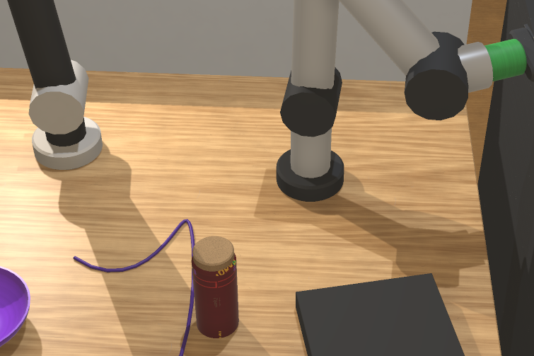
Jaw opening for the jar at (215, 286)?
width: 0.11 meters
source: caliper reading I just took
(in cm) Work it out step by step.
Actual size ≈ 11.0 cm (given)
Answer: 11.0 cm
